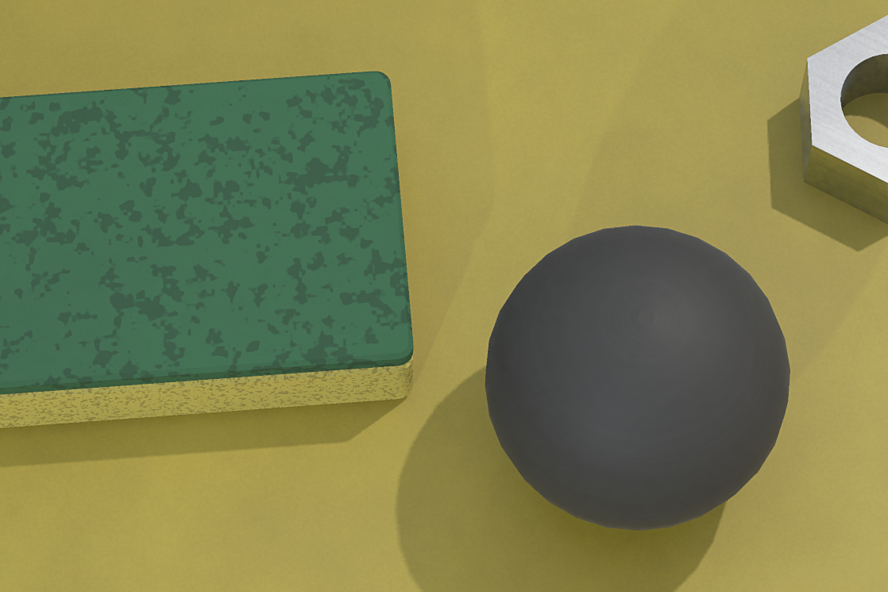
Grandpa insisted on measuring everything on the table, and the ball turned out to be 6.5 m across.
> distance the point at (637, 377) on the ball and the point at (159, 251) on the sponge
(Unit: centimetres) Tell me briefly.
Around 12 centimeters.
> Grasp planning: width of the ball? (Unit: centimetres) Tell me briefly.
It looks closer to 6.5 centimeters, so I'd double-check that 6.5 m.
